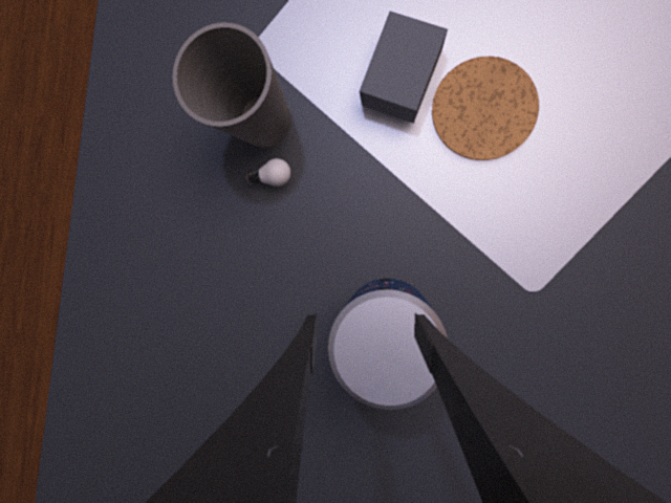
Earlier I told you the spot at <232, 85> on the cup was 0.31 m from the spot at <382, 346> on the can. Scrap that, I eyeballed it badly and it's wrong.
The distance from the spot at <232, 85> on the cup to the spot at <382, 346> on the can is 0.24 m.
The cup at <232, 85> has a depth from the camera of 0.34 m.
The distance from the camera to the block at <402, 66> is 0.32 m.
